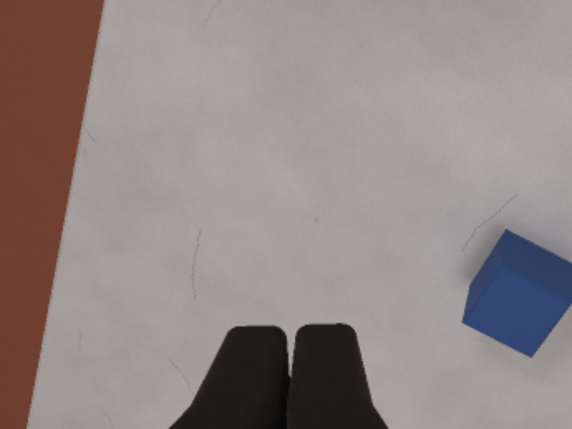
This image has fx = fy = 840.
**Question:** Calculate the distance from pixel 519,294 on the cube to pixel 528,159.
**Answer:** ~0.048 metres.

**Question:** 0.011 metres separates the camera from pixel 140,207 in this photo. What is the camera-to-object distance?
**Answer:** About 0.353 metres, going by the photo. Is 0.011 metres a typo?

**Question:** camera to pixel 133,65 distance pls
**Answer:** ~0.324 metres.

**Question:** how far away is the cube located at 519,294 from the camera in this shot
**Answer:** ~0.284 metres.

